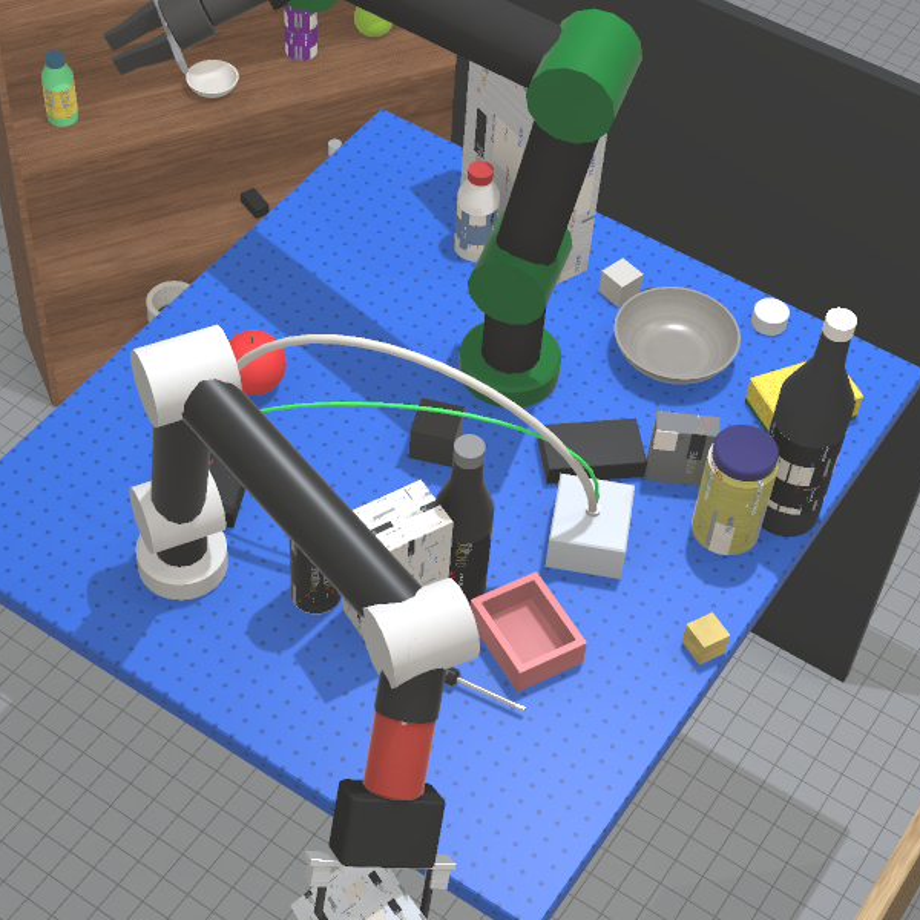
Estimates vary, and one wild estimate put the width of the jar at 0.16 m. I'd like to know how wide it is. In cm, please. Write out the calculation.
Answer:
Depth ≈ 195.3 cm
Edges: (700, 479), (768, 499)
Span in pixels = √((768 − 700)² + (499 − 479)²) = 71 px
Focal length ≈ 1890 px
Actual span = depth × span in pixels / focal length = 195.3 × 71 / 1890 = 7.3 cm
